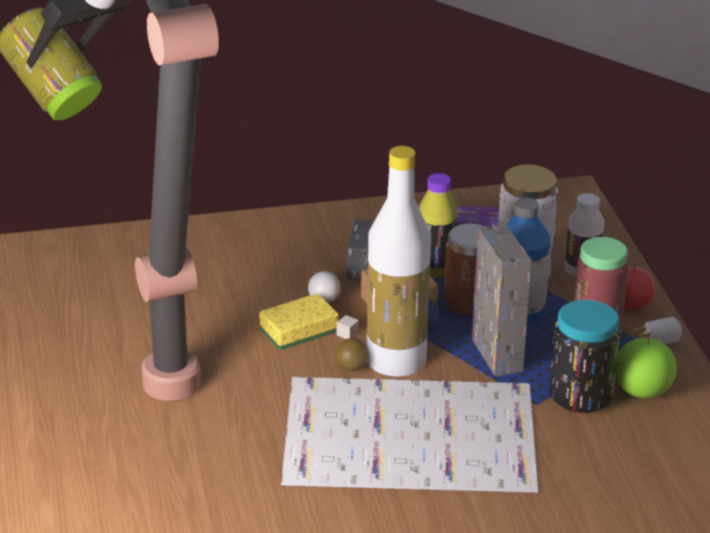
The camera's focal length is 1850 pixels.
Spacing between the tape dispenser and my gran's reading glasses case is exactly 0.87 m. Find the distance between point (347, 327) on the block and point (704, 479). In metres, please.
About 0.5 m.
